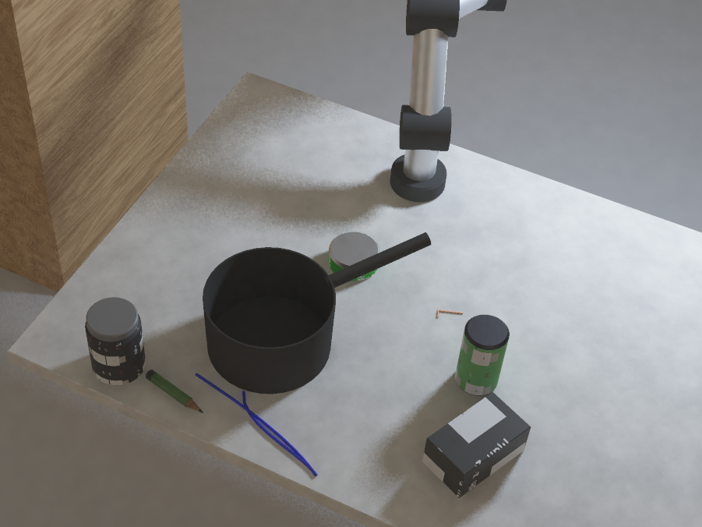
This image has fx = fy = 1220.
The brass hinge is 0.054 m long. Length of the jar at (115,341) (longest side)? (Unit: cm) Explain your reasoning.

Distance ≈ 181.5 cm
Opposite edges: (108, 298), (122, 383)
Apparent size = √((122 − 108)² + (383 − 298)²) = 86 px
True size = distance × apparent size ÷ focal length = 181.5 × 86 ÷ 1220 = 12.8 cm
